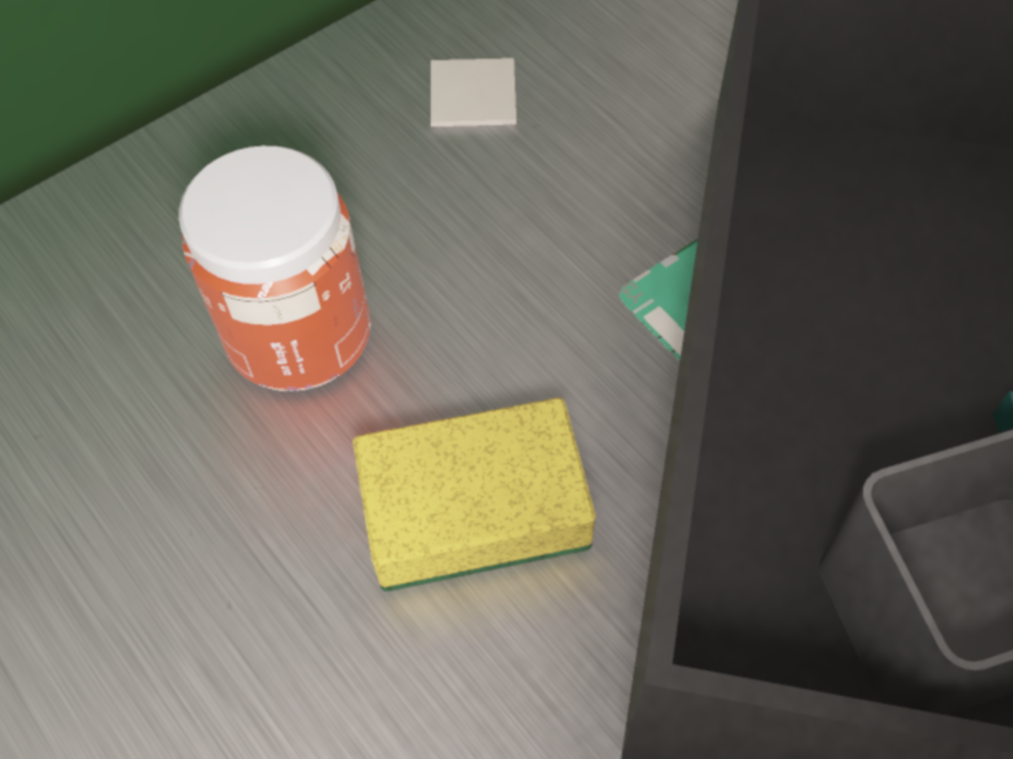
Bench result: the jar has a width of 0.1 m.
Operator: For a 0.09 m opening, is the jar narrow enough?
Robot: no
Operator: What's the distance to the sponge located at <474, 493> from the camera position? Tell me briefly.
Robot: It's 0.7 m away.
